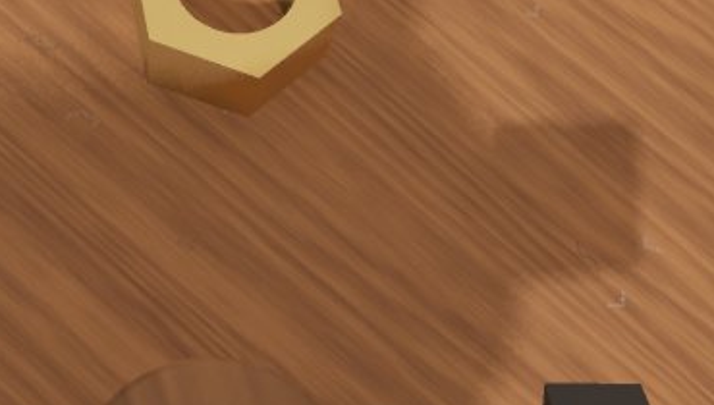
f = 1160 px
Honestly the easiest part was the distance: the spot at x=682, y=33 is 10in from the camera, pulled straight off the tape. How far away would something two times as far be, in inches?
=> 20in
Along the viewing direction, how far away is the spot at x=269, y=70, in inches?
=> 8in
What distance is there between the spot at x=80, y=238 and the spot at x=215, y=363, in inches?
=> 2in
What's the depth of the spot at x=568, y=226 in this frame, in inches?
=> 9in
